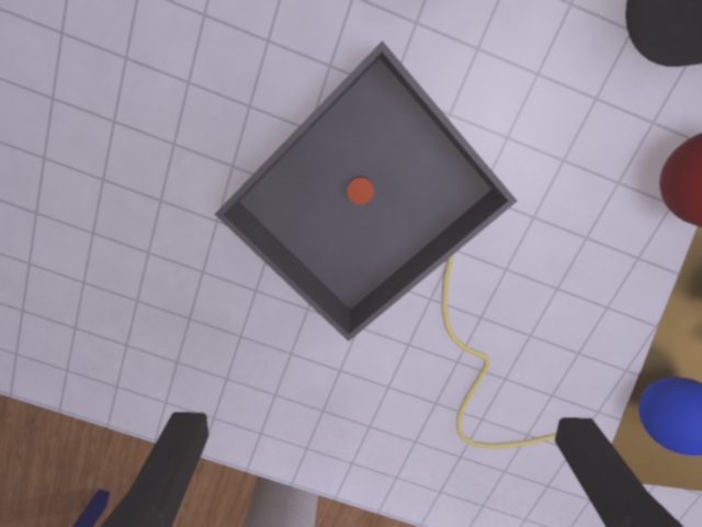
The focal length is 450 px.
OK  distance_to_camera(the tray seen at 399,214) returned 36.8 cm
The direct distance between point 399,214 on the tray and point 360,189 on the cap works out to 4.1 cm.
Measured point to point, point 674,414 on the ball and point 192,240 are 42.2 cm apart.
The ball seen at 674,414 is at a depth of 36.5 cm.
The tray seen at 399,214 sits 36.8 cm from the camera.
